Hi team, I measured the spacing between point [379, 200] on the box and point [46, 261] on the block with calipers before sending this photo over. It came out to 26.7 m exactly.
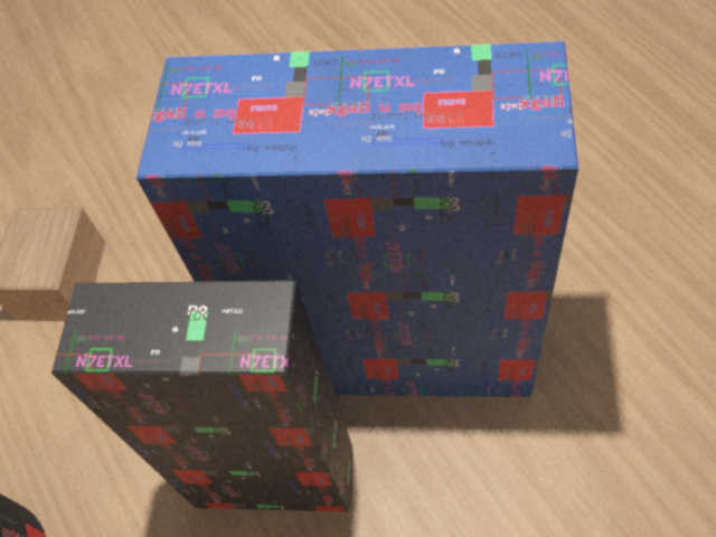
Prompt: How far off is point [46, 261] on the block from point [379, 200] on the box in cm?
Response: About 26.7 centimeters, going by the photo. Is 26.7 m a typo?

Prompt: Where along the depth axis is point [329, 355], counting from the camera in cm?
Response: 40.6 centimeters.

